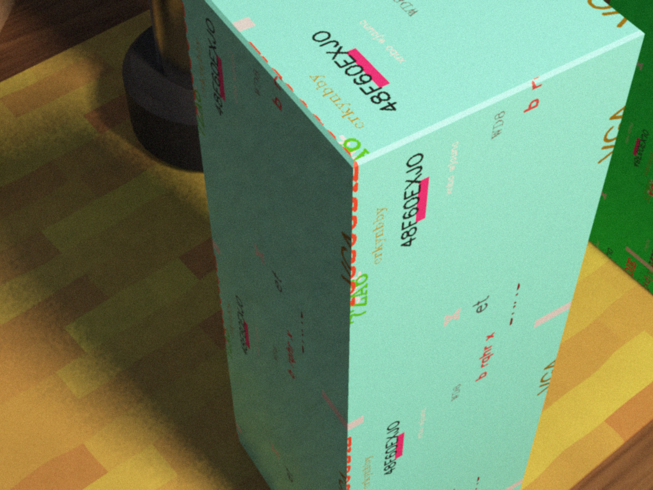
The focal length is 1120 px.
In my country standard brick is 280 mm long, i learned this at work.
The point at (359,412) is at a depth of 275 mm.
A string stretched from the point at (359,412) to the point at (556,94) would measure 94 mm.
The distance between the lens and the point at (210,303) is 438 mm.
